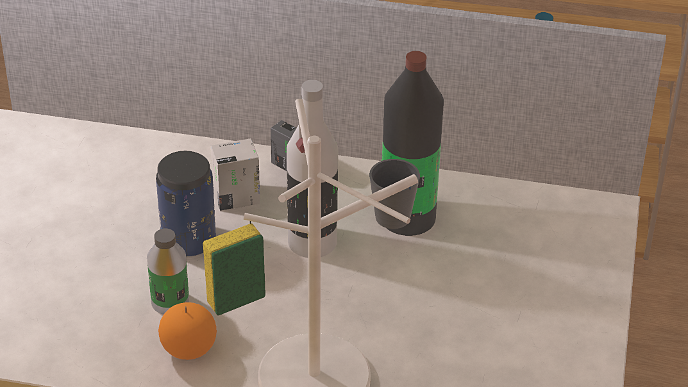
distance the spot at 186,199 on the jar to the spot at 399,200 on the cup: 0.4 m
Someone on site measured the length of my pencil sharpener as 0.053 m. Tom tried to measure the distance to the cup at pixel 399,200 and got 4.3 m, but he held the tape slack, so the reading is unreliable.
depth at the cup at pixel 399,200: 2.1 m
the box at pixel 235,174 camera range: 2.4 m
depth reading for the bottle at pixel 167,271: 2.2 m
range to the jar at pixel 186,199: 2.3 m
